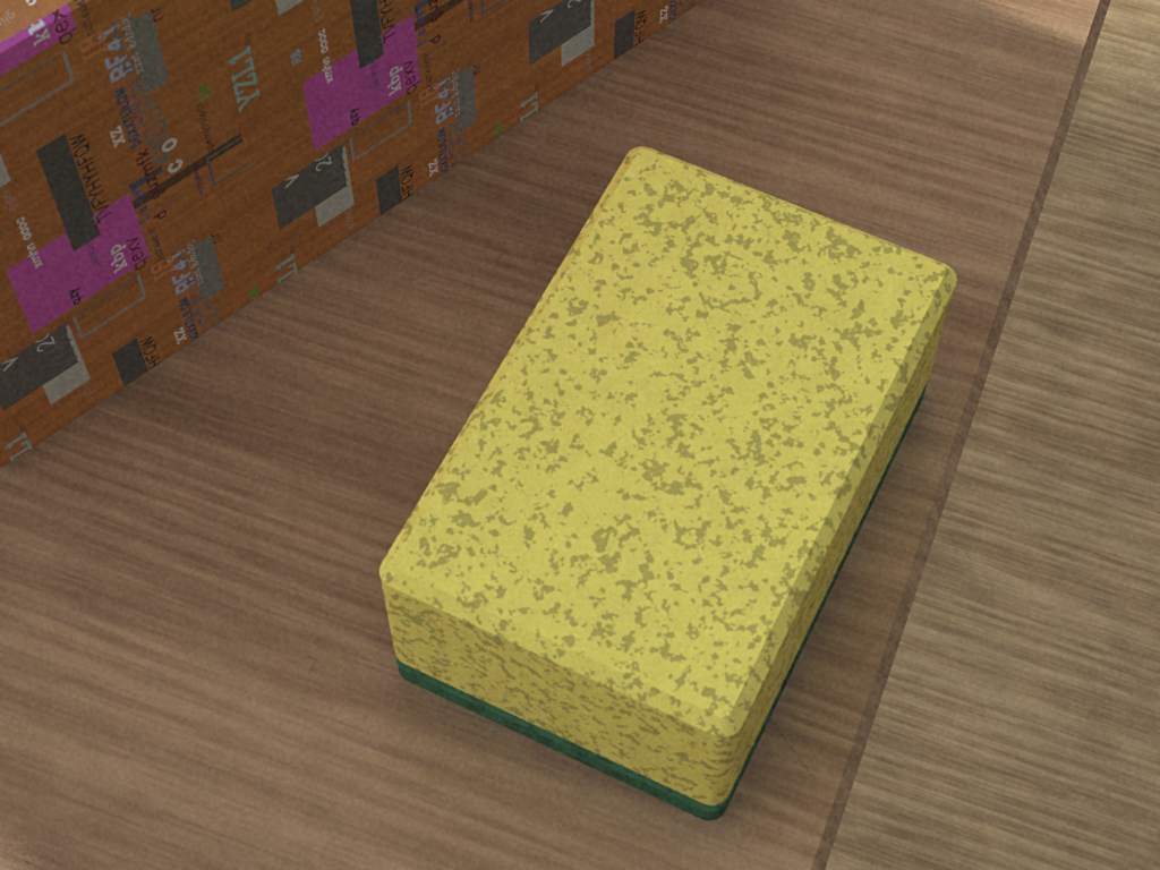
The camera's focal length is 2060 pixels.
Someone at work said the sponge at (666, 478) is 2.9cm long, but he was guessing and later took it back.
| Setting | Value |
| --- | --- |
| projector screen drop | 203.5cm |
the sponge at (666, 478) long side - 9.2cm
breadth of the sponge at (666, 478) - 6.2cm
